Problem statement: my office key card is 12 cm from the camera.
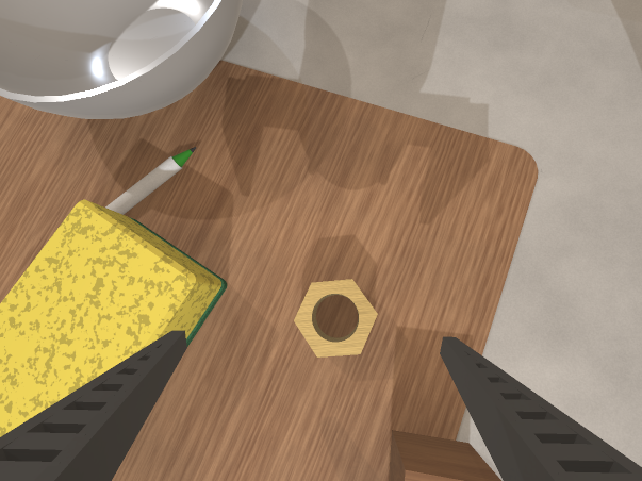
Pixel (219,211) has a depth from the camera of 16 cm.
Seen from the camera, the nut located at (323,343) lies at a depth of 13 cm.
